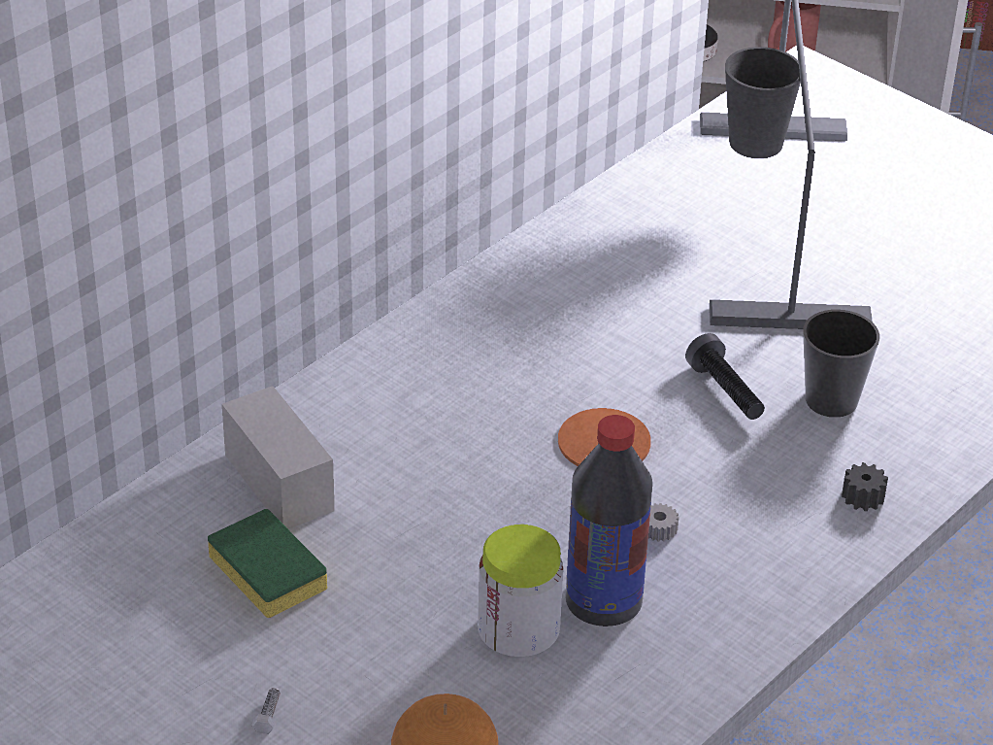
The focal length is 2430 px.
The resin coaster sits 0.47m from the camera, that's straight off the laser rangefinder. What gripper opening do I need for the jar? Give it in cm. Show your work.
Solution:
Distance ≈ 199.8 cm
Edges: (478, 589), (561, 591)
Apparent size = √((561 - 478)² + (591 - 589)²) = 83 px
Real size = distance × apparent size / focal length = 199.8 × 83 / 2430 = 6.8 cm
